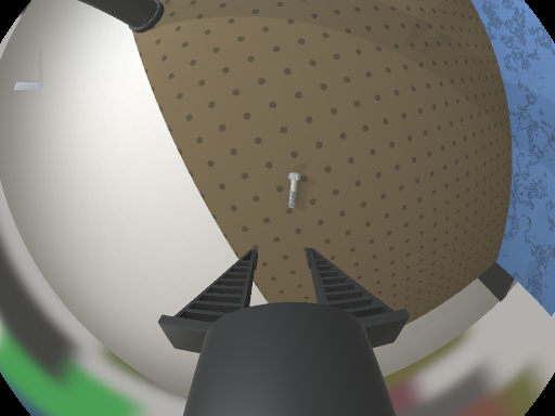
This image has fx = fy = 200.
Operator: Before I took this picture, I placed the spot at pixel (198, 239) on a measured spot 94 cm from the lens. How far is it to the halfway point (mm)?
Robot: 470
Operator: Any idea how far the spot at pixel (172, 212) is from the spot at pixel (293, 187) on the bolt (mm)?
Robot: 809
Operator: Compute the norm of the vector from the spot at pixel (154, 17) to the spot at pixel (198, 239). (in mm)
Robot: 920
